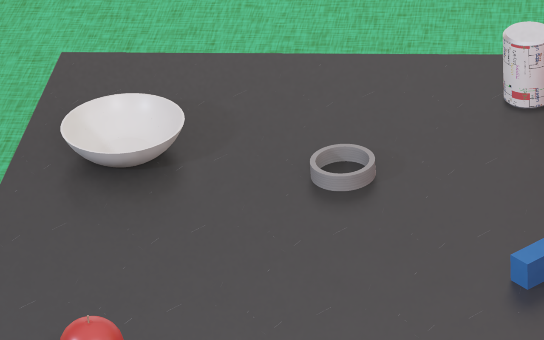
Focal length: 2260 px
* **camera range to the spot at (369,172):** 3.15 m
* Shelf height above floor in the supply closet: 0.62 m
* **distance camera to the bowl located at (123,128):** 3.32 m
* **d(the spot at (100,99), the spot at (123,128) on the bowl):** 0.05 m
